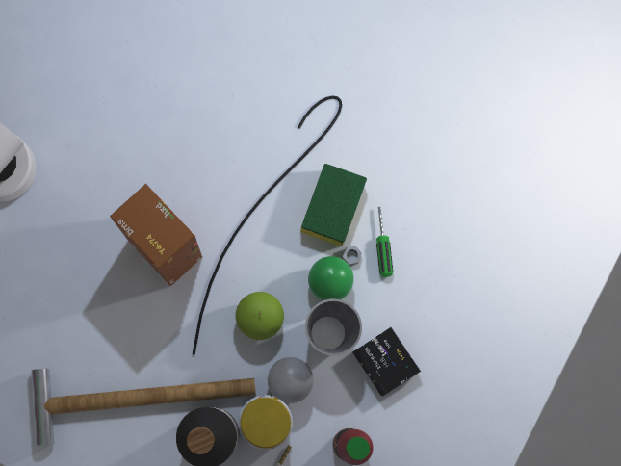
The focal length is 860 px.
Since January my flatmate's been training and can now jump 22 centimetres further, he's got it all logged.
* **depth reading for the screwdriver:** 127 centimetres
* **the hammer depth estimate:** 124 centimetres
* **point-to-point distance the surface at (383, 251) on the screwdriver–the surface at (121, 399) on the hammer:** 44 centimetres
